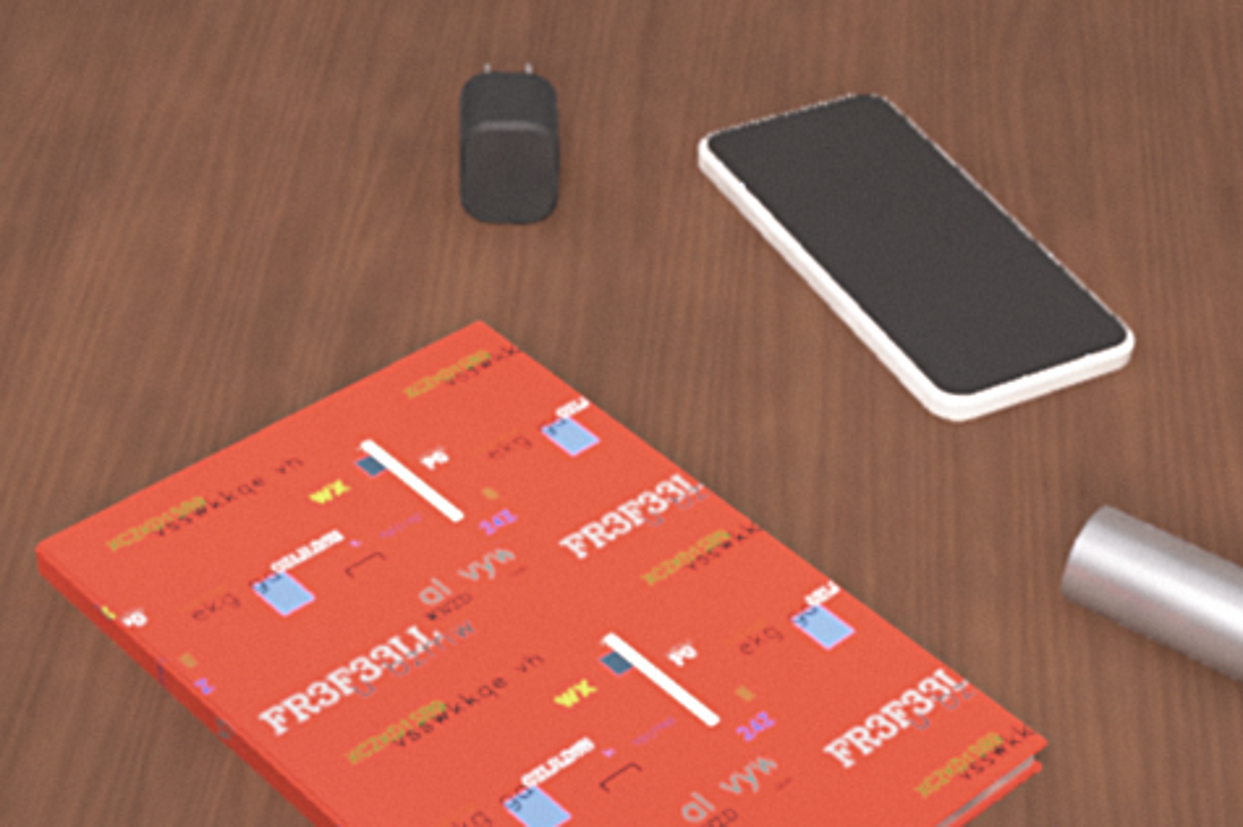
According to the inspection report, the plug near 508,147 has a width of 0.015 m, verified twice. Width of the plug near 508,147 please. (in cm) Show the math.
Actual size = 1.5 cm, as given
There's nothing to calculate: the width is 1.5 cm.
